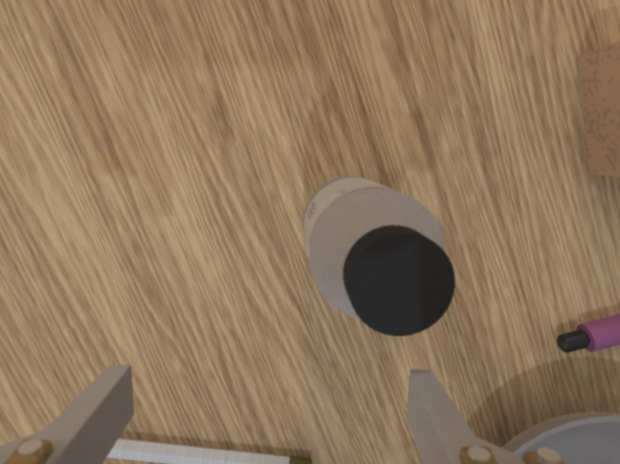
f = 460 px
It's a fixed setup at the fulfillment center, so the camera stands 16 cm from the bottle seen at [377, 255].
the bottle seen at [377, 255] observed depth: 16 cm
